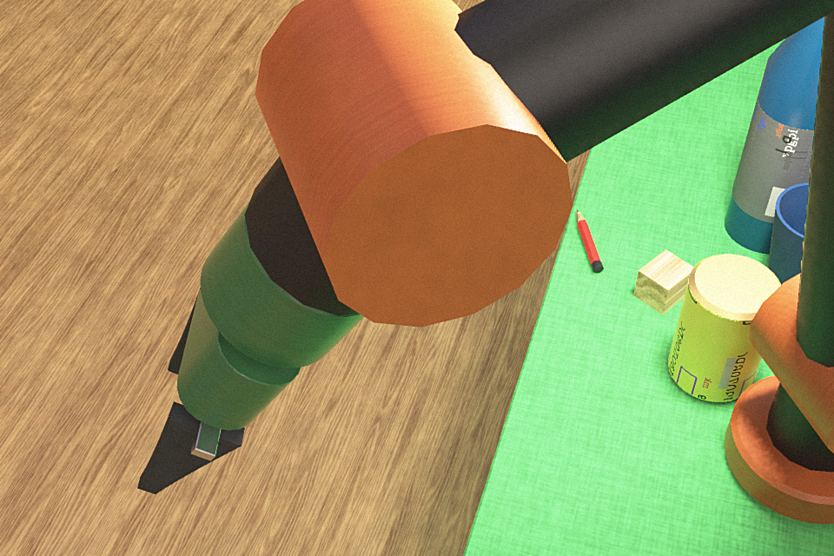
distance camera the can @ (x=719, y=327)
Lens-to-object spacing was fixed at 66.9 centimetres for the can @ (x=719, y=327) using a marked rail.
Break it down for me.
Depth ≈ 66.9 cm (from the question)
There's nothing to calculate: the depth is 66.9 cm.
